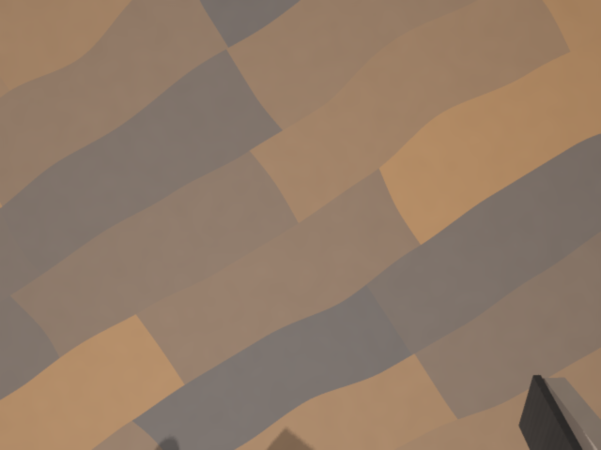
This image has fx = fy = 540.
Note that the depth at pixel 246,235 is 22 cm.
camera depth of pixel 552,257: 21 cm
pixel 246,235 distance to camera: 22 cm
